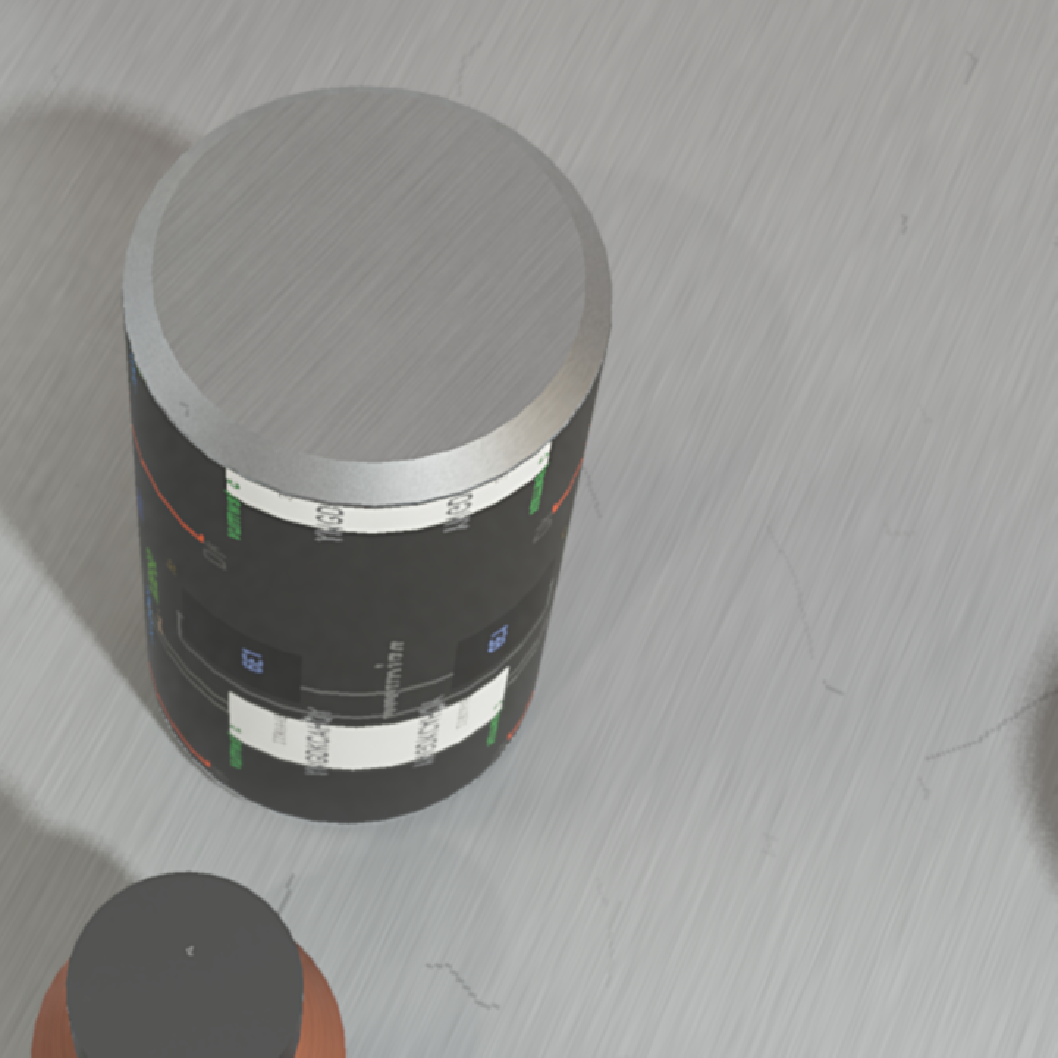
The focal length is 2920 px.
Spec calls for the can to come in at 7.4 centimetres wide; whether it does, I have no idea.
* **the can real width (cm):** 6.4
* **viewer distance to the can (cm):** 37.6
